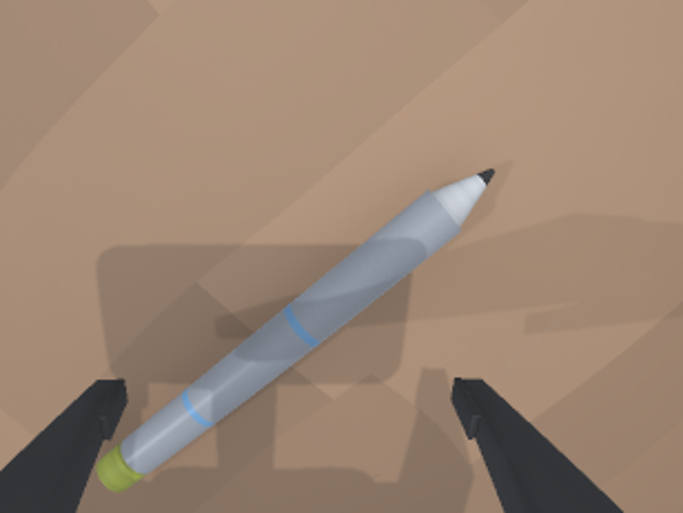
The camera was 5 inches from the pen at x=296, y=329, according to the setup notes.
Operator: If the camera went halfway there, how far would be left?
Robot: 2.5 inches.
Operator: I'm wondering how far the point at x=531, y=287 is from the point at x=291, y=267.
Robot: 2.5 inches.
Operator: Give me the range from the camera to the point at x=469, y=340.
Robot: 5.8 inches.
